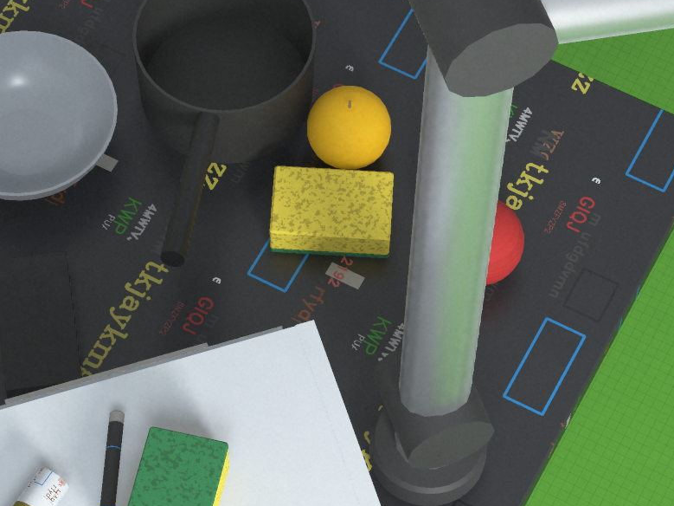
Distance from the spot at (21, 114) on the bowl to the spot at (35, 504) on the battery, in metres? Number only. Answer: 0.65
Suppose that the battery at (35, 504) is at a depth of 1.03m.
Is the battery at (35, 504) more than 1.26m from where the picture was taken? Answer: no
